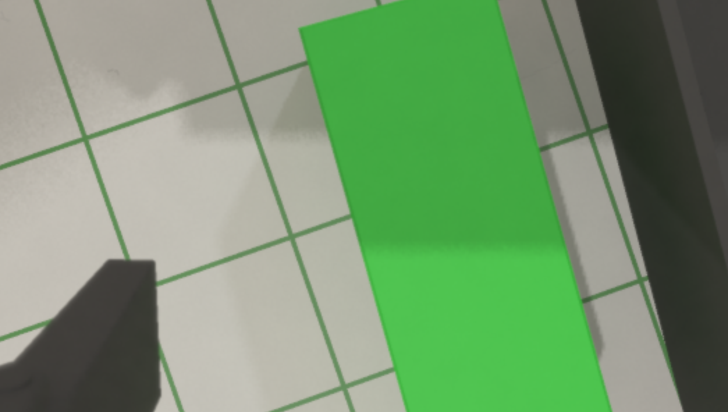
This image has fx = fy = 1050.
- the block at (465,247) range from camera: 19.8 centimetres
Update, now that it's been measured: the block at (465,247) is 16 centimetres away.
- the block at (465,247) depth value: 16 centimetres
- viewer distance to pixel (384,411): 20.2 centimetres
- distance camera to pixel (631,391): 20.3 centimetres
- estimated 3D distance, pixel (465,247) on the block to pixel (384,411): 5.5 centimetres
